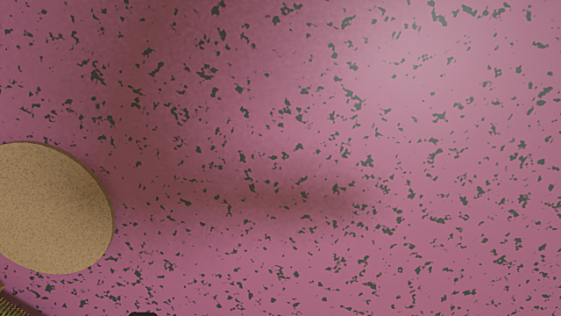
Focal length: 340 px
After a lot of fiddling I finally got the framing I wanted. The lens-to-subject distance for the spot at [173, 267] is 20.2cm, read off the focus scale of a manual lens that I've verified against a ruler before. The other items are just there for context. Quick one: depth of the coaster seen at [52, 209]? Depth: 18.9cm.
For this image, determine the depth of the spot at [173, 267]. The depth is 20.2cm.
